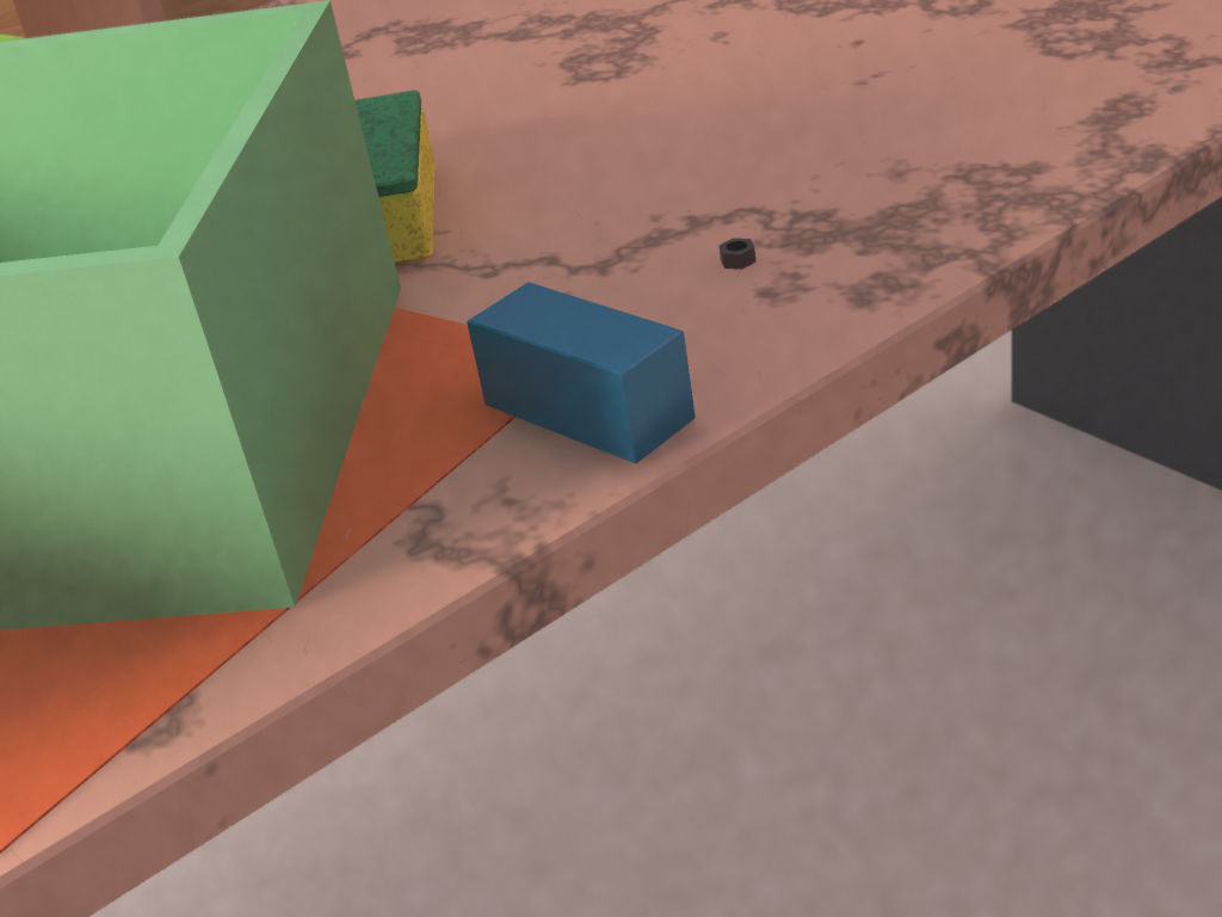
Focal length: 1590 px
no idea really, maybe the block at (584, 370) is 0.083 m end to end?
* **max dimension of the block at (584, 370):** 0.081 m.
